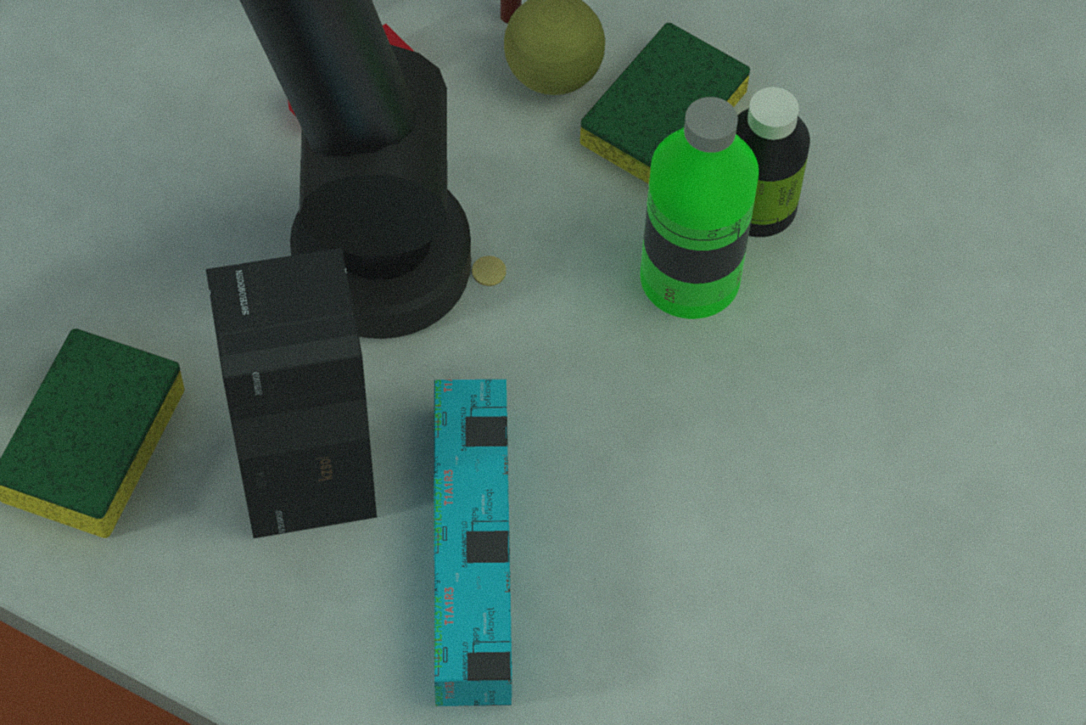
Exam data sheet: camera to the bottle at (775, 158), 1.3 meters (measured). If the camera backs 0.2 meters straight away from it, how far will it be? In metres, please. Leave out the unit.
1.5
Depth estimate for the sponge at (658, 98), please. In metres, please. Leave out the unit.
1.4
